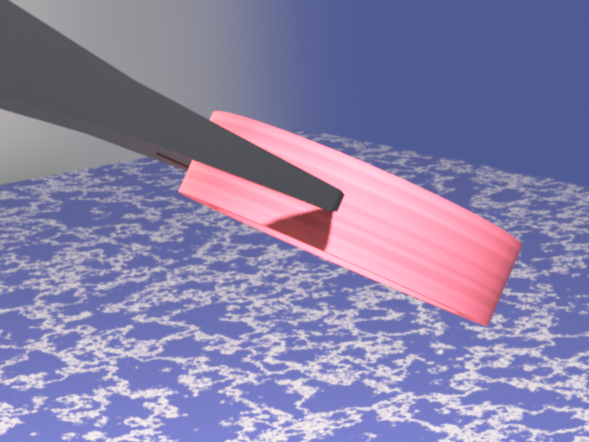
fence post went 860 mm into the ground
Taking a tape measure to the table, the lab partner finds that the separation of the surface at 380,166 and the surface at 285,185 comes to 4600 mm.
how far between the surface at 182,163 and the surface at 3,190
Roughly 4492 mm.

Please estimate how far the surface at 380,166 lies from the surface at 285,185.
4600 mm.

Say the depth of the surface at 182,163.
Roughly 379 mm.

